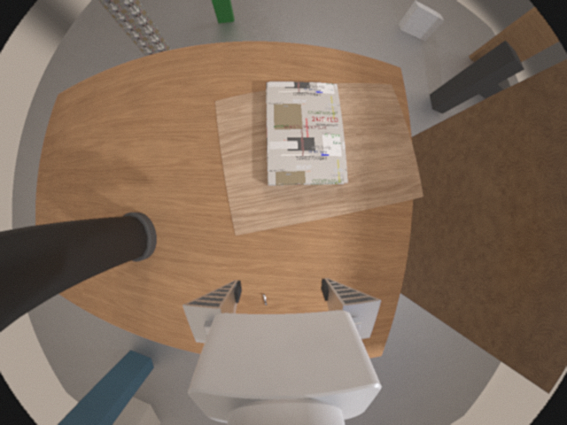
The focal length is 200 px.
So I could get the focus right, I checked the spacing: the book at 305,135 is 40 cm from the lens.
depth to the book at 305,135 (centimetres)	40
